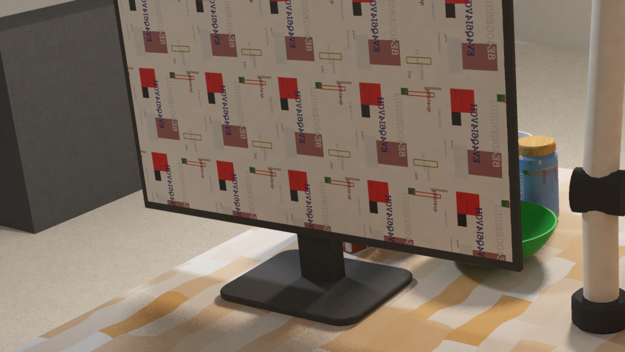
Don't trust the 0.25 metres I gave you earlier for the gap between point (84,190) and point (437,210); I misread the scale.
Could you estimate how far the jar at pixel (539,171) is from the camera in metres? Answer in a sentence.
Relative to the camera, the jar at pixel (539,171) sits at a depth of 1.52 metres.
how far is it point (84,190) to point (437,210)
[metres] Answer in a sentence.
Measured in 3D, the distance from point (84,190) to point (437,210) is 3.15 metres.
